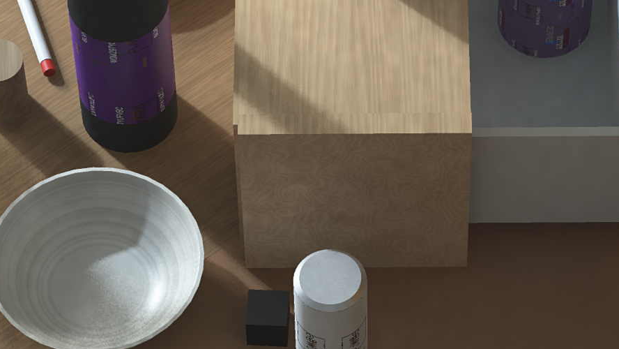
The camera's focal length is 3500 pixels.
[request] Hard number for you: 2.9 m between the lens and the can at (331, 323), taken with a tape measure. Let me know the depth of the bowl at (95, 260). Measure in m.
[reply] 3.09 m
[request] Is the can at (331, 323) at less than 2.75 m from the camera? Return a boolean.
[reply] false
